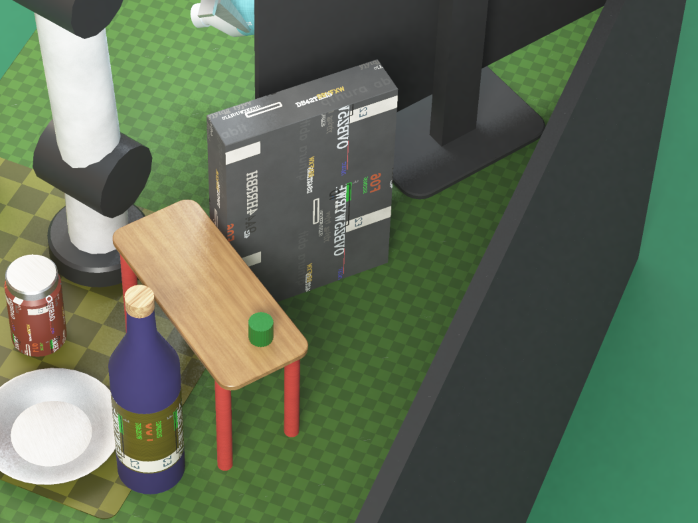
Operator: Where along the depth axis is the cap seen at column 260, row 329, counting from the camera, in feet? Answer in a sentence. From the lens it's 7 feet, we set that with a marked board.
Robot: The scene depth at the cap seen at column 260, row 329 is 7 feet.
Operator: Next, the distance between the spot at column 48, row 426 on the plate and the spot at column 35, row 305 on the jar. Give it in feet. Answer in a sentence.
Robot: The segment joining the spot at column 48, row 426 on the plate and the spot at column 35, row 305 on the jar has a length of 0.4 feet.
